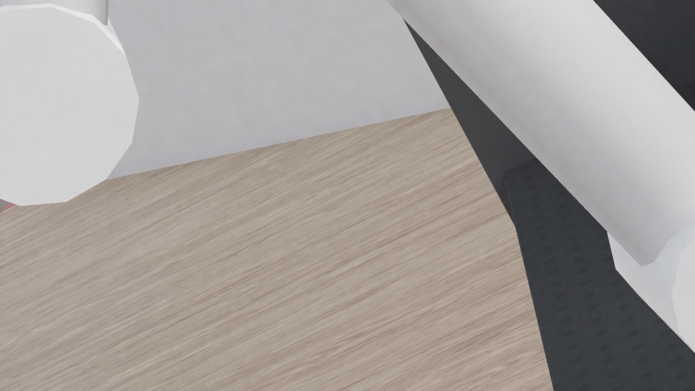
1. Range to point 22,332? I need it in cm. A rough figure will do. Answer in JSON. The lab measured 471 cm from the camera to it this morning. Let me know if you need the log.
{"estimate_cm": 471}
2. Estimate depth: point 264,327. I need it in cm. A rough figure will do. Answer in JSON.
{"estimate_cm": 411}
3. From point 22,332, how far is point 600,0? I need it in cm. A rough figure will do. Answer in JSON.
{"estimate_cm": 323}
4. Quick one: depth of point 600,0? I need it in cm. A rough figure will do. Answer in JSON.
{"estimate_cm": 162}
